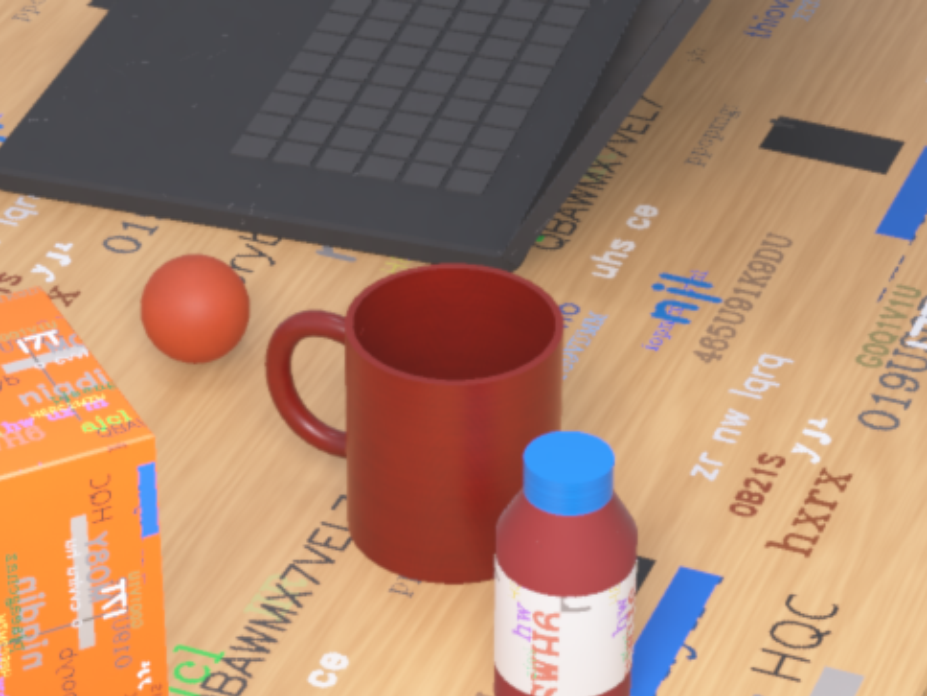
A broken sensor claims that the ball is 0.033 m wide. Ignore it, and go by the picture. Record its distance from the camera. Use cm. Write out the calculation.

Actual span ~ 4.1 cm
Opposite edges: (157, 270), (232, 346)
Span in pixels = sqrt((232 - 157)**2 + (346 - 270)**2) = 107 px
Focal length ~ 3470 px
Distance from the camera = focal length * actual span / span in pixels = 3470 * 4.1 / 107 = 133.0 cm
